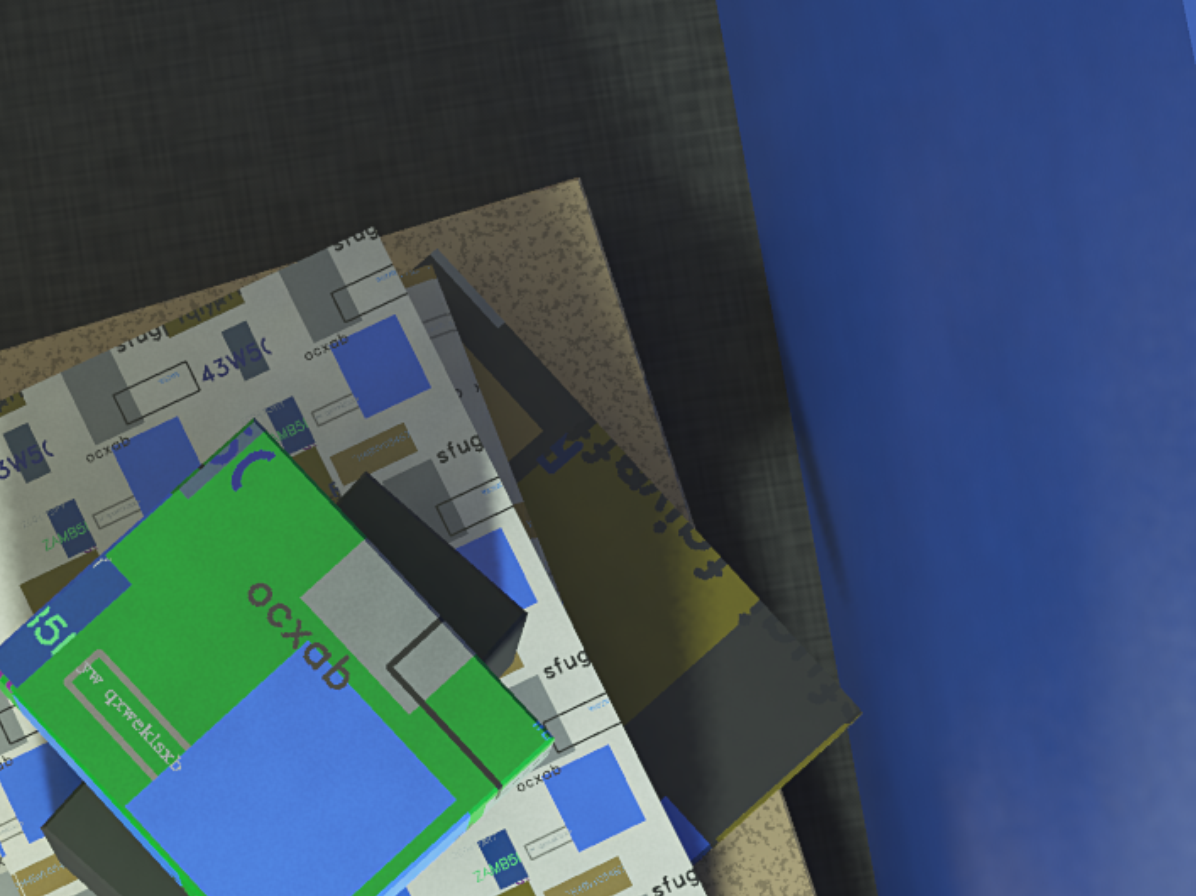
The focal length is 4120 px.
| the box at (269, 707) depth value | 79.9 cm. |
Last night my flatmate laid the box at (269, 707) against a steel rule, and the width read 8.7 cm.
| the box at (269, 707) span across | 8.7 cm. |
